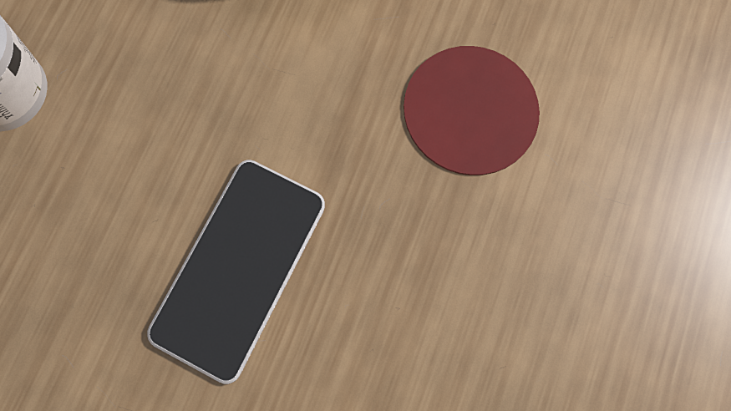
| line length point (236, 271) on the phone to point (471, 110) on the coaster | 0.216 m |
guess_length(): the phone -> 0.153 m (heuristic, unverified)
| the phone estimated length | 0.149 m |
